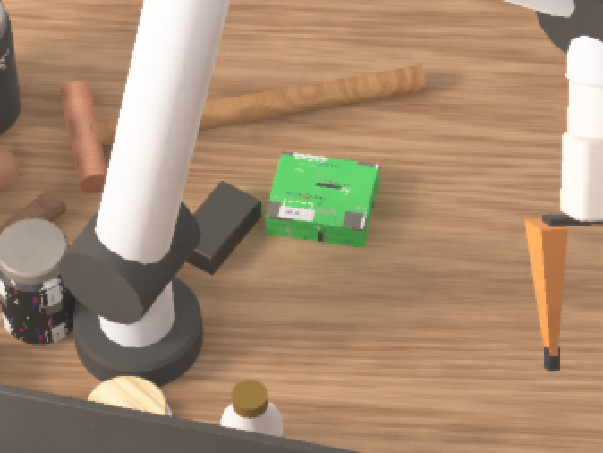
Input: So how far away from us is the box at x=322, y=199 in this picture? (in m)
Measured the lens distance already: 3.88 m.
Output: 3.88 m
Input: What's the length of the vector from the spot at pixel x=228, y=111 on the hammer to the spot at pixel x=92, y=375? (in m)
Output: ~0.29 m
